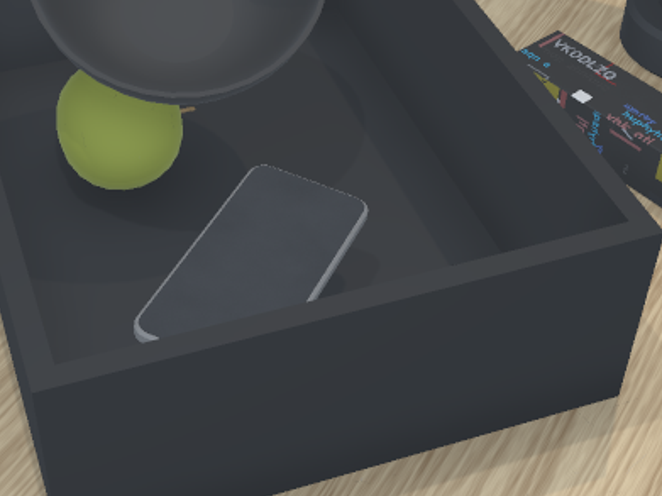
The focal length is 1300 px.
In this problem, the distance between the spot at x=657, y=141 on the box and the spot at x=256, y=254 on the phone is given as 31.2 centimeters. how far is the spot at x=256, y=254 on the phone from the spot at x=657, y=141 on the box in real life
31.2 centimeters
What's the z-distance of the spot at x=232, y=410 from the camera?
68.6 centimeters
